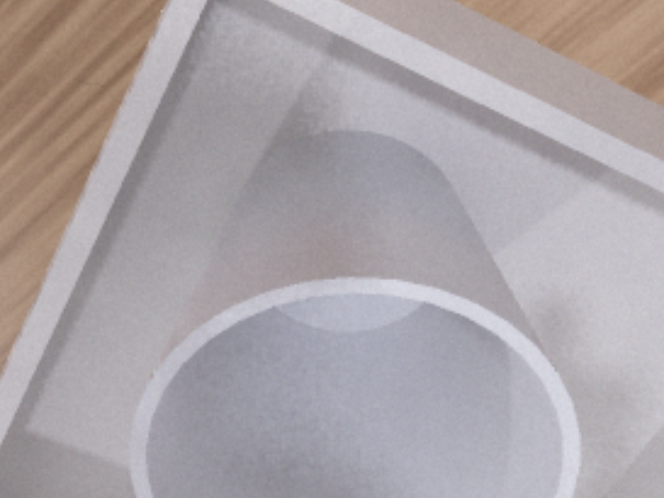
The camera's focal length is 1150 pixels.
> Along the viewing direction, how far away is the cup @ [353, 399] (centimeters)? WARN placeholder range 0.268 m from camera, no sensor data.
Roughly 27.4 cm.
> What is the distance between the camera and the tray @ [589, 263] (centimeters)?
I'd estimate 28.7 cm.
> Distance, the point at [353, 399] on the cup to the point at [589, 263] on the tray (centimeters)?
It's about 6.9 cm.
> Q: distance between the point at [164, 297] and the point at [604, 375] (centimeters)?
The distance is about 11.7 cm.
